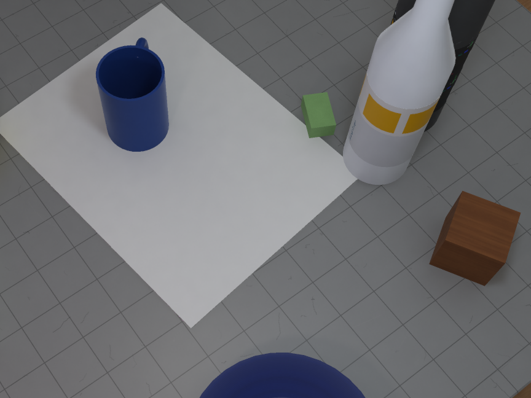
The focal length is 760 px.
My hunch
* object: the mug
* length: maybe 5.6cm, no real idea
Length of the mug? Maybe 12cm.
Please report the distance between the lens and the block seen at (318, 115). Looks like 88.3cm.
